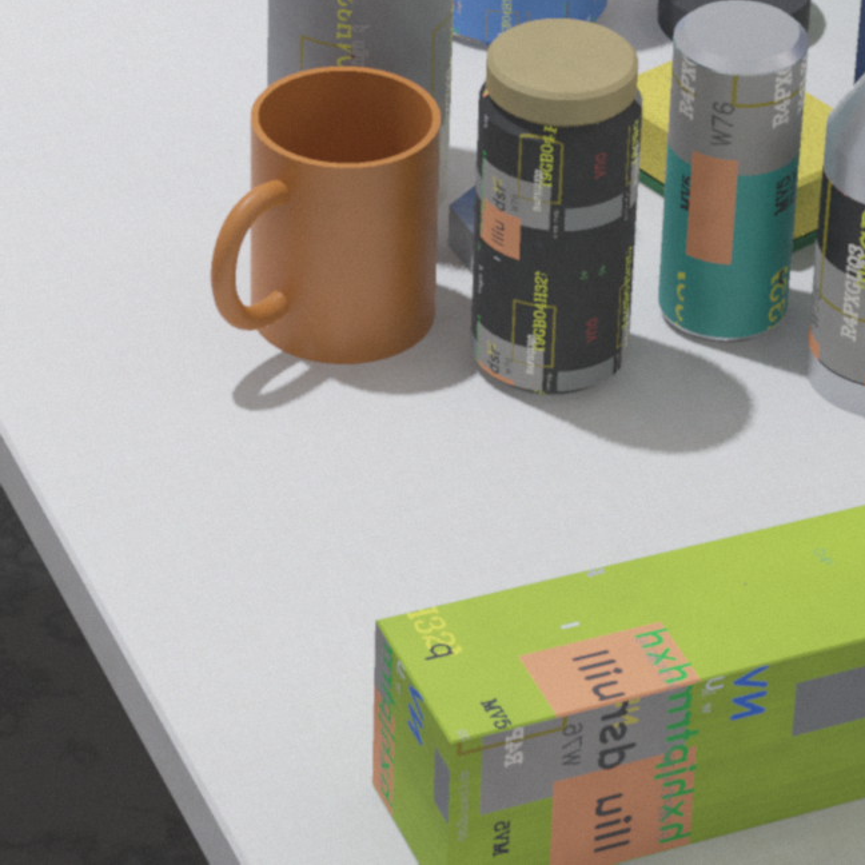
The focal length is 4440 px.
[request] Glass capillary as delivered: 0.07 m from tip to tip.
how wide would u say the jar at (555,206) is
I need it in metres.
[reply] 0.06 meters
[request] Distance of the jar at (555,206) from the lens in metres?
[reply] 1.7 meters
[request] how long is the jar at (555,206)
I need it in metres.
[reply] 0.15 meters
